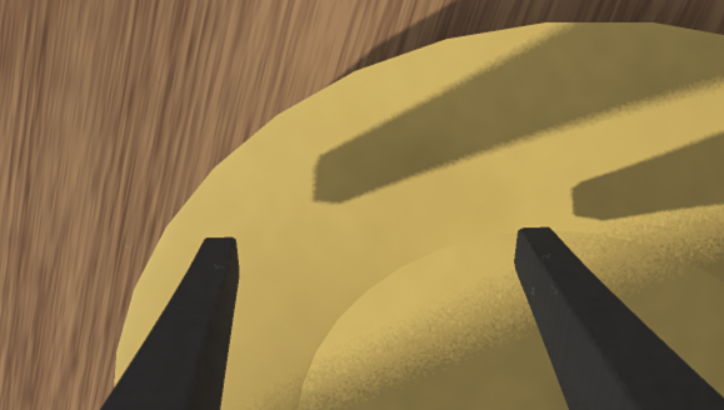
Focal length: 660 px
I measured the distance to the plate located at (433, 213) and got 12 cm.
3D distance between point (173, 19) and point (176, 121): 2 cm
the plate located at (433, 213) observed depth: 12 cm
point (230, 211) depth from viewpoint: 12 cm
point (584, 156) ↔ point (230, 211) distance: 6 cm
